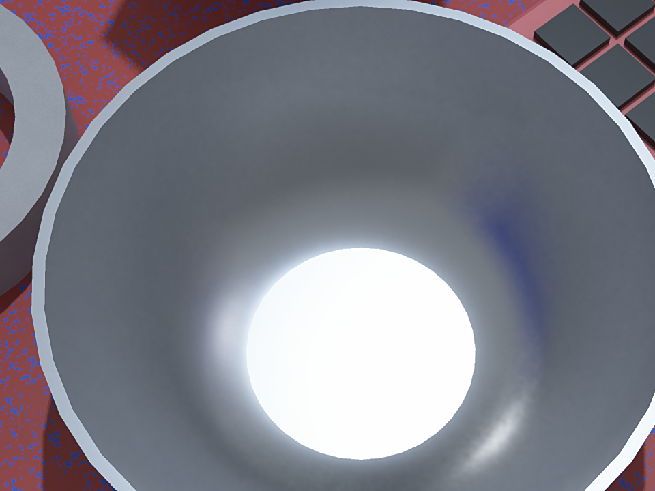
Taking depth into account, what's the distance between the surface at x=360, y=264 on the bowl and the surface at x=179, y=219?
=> Approximately 5.2 cm
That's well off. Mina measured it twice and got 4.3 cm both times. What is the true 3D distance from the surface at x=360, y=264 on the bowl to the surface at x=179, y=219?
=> 4.3 cm
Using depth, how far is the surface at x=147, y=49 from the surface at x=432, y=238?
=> Approximately 9.1 cm
